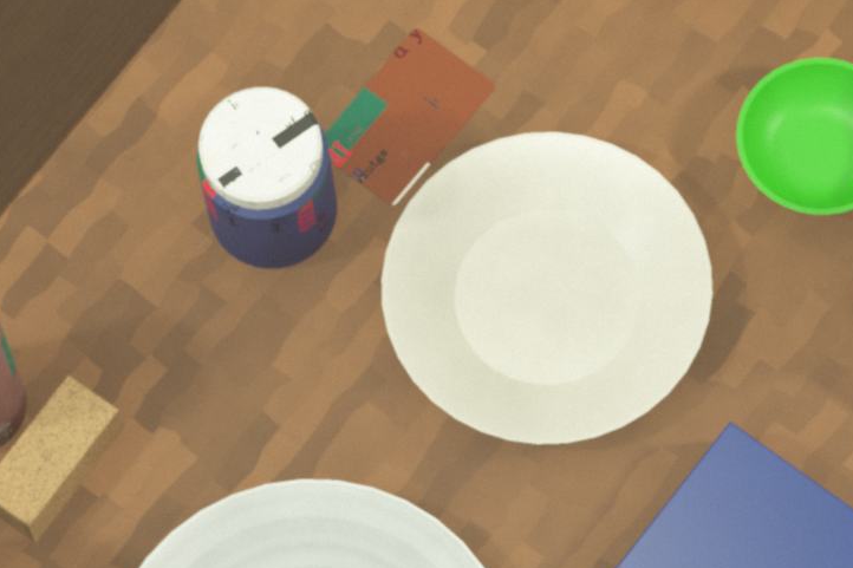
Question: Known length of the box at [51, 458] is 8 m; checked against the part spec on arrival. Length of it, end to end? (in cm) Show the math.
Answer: 8 m can't be right, so I'll go by the picture.
Depth ≈ 248.5 cm
Opposite edges: (4, 520), (99, 397)
Apparent size = √((99 - 4)² + (520 - 397)²) = 155 px
Focal length ≈ 4950 px
Real size = depth · apparent size / focal length = 248.5 · 155 / 4950 = 7.8 cm
